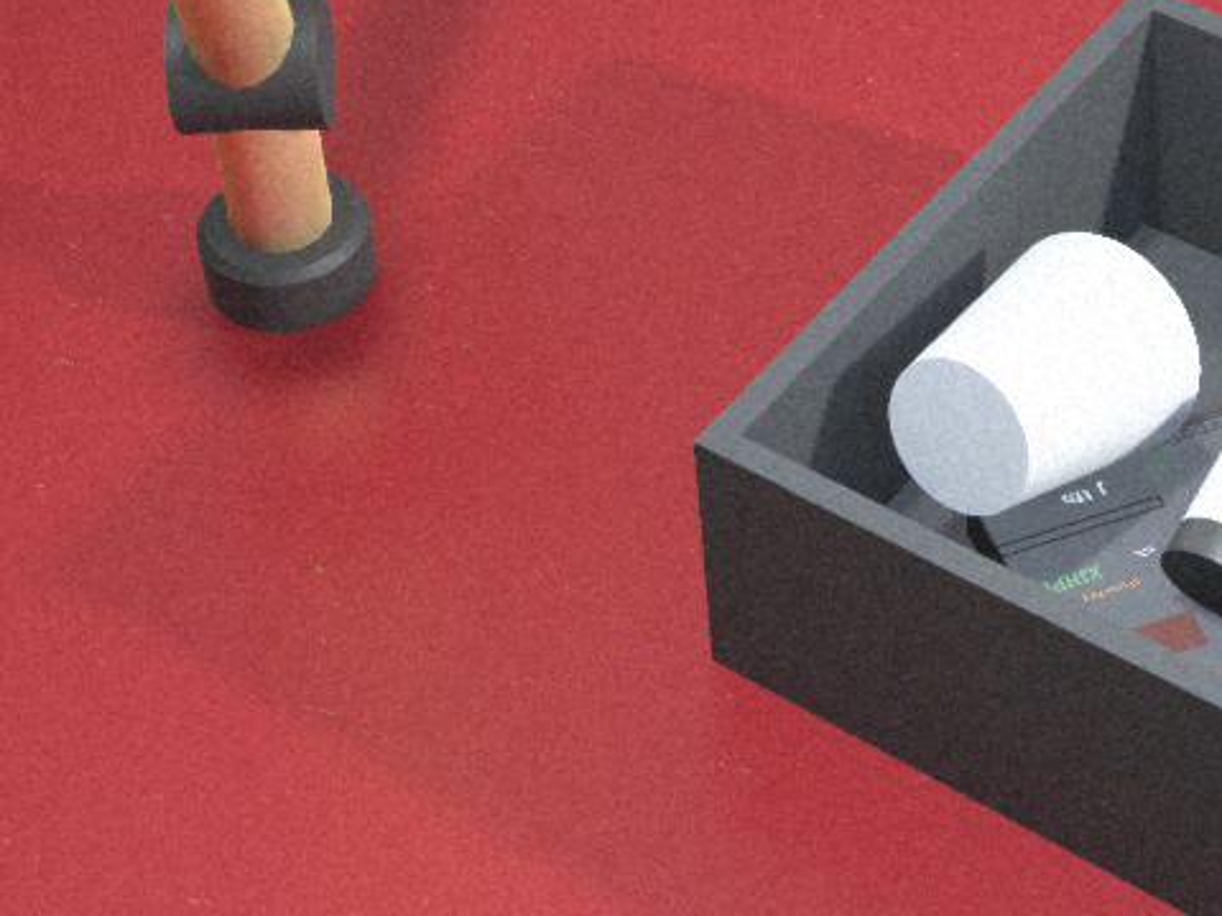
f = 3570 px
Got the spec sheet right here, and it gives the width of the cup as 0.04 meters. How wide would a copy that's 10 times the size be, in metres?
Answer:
0.4
